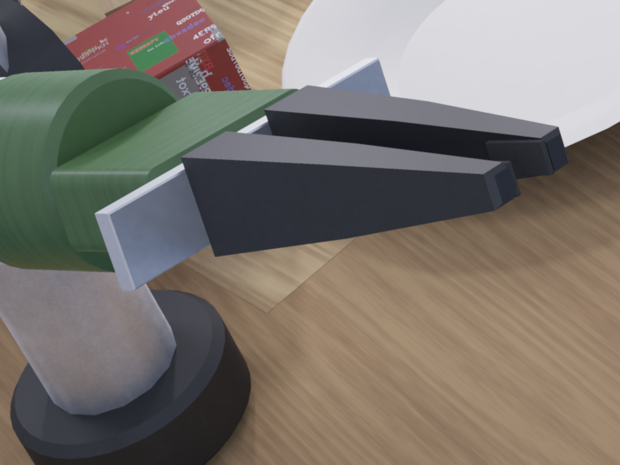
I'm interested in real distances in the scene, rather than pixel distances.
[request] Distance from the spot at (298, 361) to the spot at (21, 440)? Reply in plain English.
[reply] Roughly 118 mm in a straight line.
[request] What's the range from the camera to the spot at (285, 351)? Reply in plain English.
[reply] I'd estimate 1184 mm.
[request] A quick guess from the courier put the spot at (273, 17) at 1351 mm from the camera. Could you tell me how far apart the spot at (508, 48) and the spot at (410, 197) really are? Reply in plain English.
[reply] It comes to 577 mm.
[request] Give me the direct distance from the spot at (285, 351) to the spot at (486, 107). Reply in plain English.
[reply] Roughly 151 mm.
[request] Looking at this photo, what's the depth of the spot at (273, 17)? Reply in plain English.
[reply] The spot at (273, 17) sits about 1382 mm away.
